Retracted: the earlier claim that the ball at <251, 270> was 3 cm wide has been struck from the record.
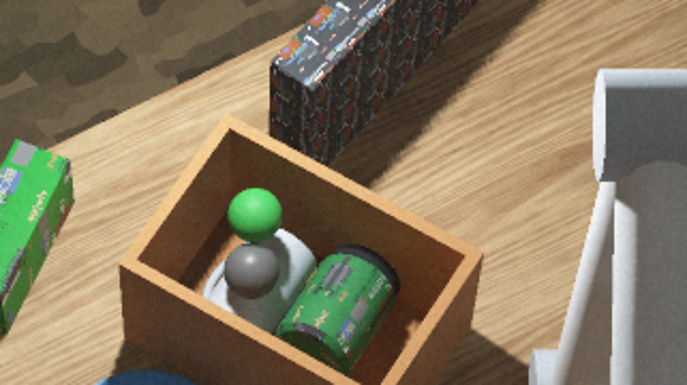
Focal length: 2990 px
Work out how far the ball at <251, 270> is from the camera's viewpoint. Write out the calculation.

Real size: about 5.6 cm
Edges: (232, 289), (271, 250)
Apparent size = sqrt((271 - 232)^2 + (289 - 250)^2) = 55 px
Distance from the camera = focal length * real size / apparent size = 2990 * 5.6 / 55 = 304.4 cm
